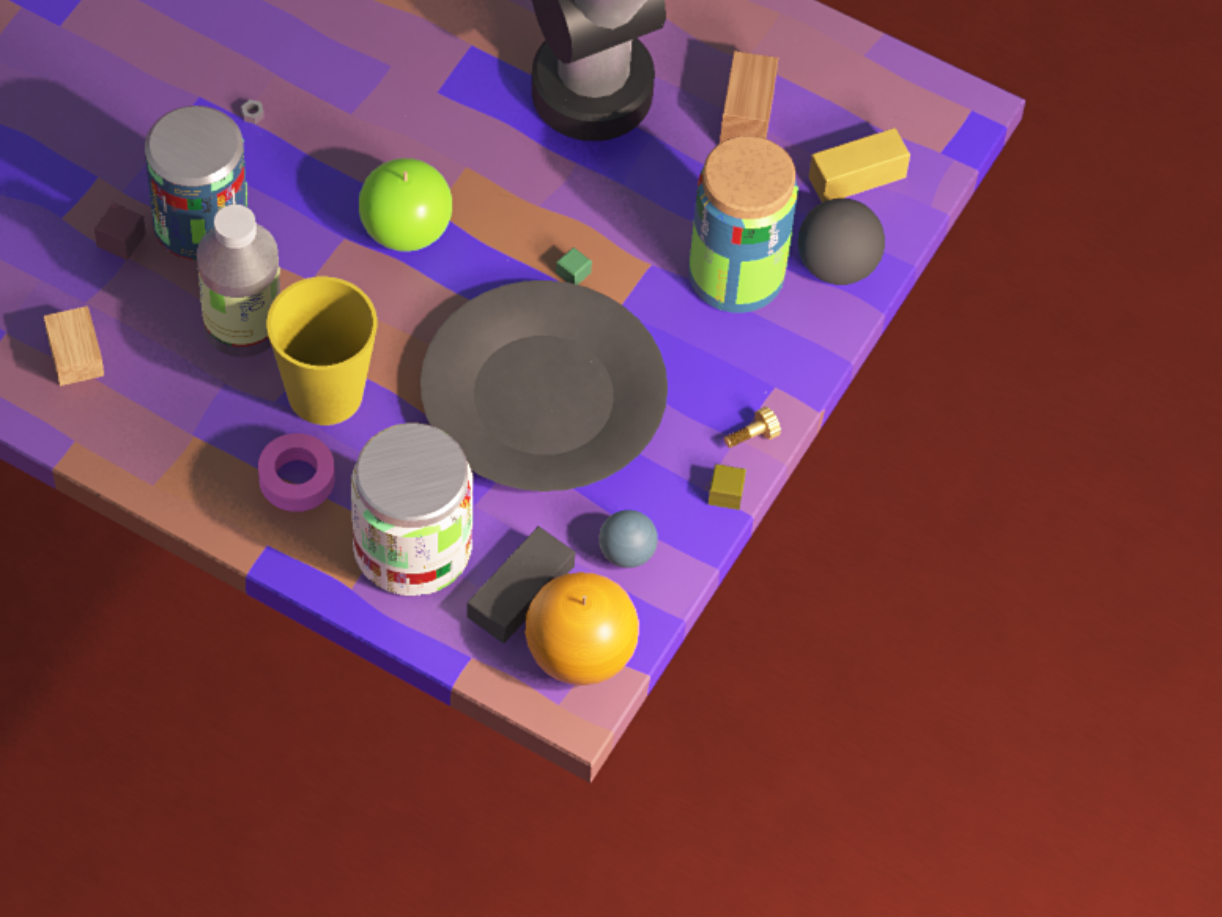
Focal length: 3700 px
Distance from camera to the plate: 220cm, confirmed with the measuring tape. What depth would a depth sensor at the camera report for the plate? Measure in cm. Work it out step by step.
Depth ≈ 220.0 cm (your figure)
So the depth is 220.0 cm.
